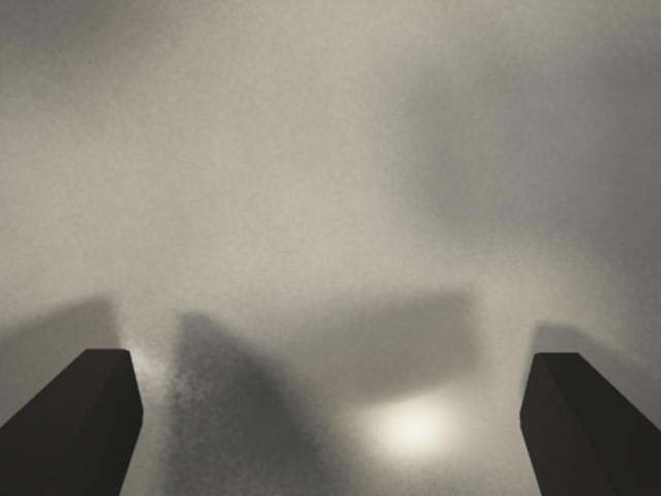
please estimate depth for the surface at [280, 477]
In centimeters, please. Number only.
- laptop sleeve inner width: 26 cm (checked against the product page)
10.9

